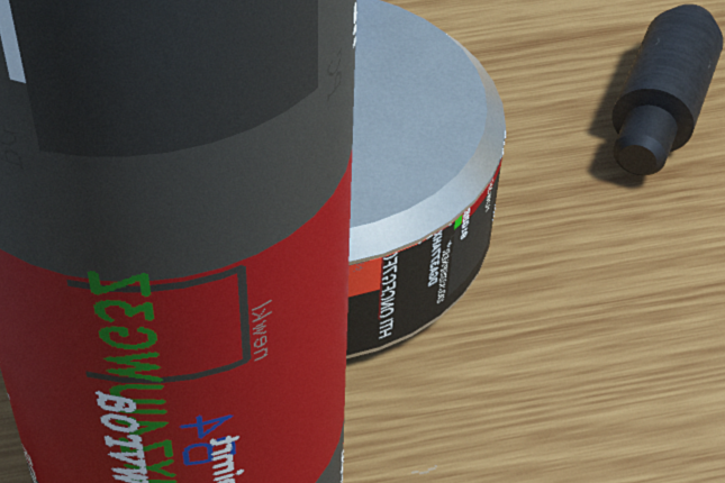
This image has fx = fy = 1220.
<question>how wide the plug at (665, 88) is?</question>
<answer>approx. 17 mm</answer>
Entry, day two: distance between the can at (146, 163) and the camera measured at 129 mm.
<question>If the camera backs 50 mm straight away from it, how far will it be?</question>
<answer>179 mm</answer>
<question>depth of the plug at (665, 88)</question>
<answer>approx. 268 mm</answer>
